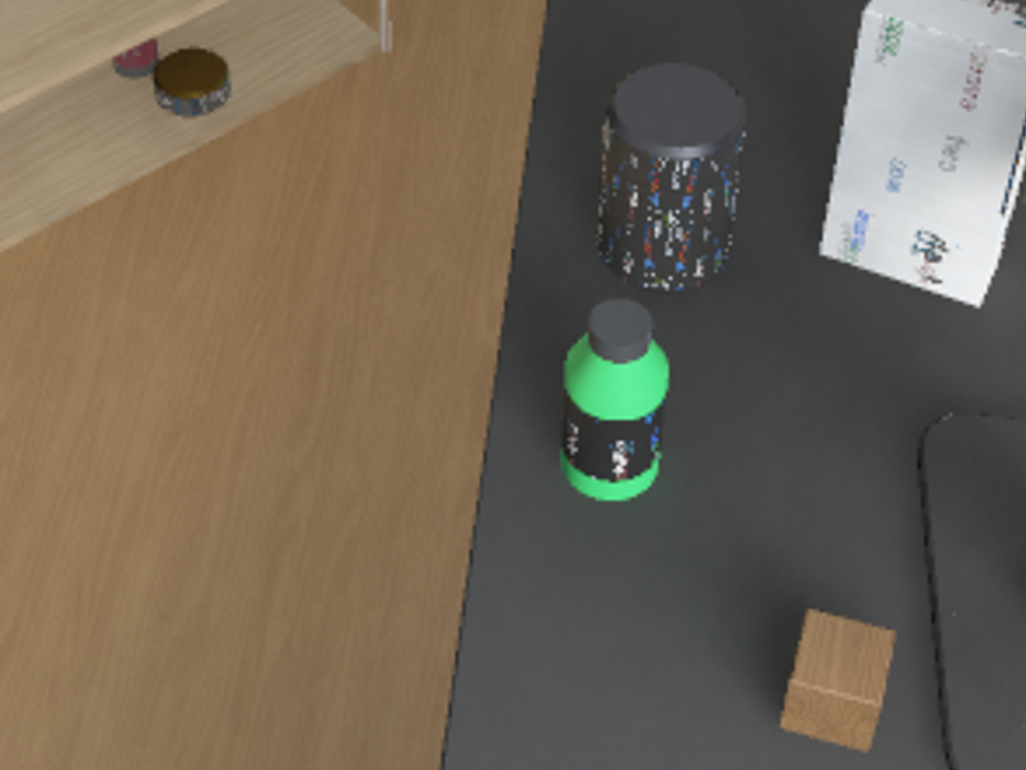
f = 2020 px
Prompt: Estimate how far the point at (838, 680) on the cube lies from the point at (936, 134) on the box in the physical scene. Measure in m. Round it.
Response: 0.3 m

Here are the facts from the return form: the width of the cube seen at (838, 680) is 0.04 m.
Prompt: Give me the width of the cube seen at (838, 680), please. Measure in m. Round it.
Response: 0.04 m

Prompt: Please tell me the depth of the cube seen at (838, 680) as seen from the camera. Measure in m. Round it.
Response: 0.91 m

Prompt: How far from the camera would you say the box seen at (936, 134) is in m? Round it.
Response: 1.05 m

